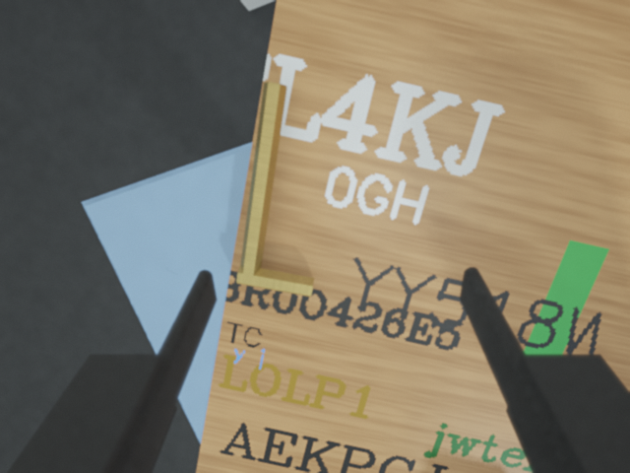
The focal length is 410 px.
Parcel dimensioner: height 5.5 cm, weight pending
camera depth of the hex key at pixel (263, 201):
15.8 cm
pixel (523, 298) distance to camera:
17.2 cm
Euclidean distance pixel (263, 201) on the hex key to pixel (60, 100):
114.4 cm
